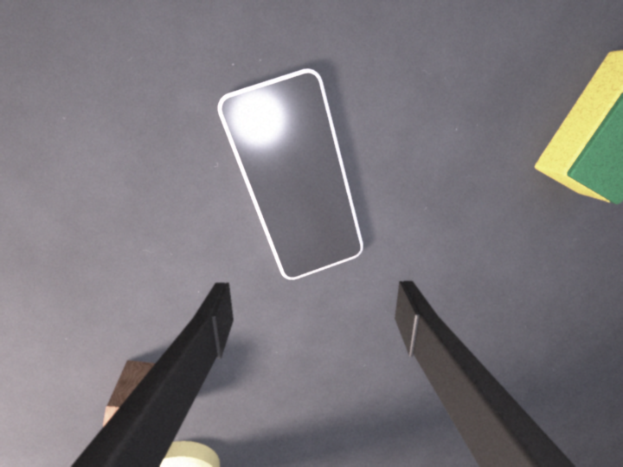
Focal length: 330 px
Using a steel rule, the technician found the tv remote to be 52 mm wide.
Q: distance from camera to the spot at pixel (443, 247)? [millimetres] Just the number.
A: 316
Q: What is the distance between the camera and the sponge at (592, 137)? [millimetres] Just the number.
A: 259
